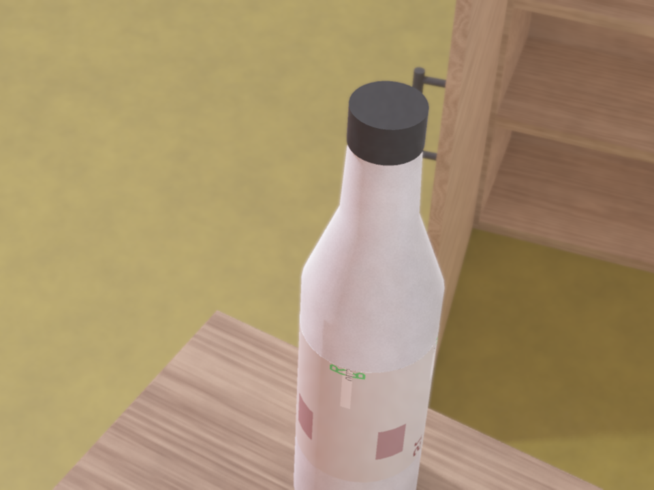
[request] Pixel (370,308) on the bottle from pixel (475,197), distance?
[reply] 1.299 m.
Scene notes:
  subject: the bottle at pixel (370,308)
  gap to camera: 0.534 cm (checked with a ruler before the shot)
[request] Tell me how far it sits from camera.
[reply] About 0.534 m, going by the photo. Is 0.534 cm a typo?
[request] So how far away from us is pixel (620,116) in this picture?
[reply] 1.771 m.
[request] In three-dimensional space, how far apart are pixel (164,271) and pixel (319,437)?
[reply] 1.235 m.
